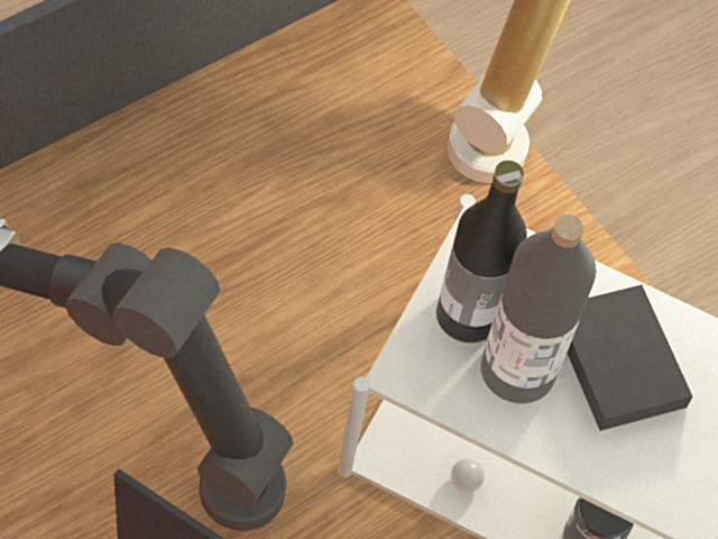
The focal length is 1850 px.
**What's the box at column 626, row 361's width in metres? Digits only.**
0.11

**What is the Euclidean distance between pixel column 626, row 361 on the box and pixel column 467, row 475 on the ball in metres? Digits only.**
0.27

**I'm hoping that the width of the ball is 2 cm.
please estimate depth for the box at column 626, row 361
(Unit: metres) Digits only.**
2.11

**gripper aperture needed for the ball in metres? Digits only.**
0.04

